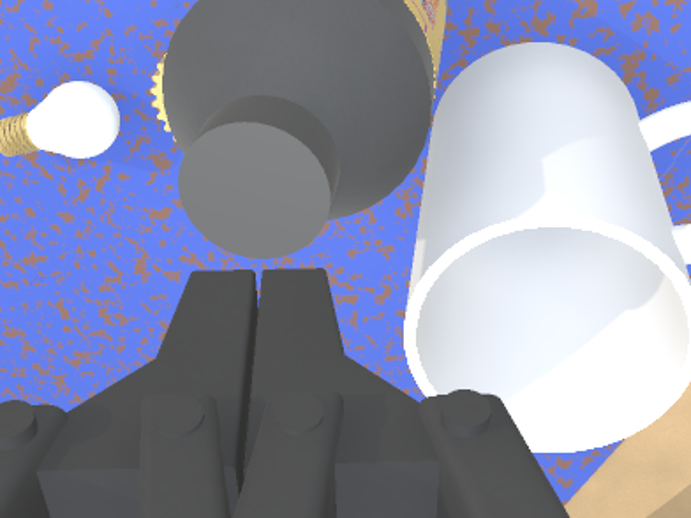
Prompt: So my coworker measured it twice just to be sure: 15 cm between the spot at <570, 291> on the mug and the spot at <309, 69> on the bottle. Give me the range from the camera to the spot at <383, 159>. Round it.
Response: Roughly 23 cm

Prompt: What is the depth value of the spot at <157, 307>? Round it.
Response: Roughly 41 cm

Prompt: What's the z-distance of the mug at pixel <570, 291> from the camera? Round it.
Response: Roughly 32 cm

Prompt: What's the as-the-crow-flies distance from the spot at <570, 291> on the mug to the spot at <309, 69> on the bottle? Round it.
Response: 15 cm

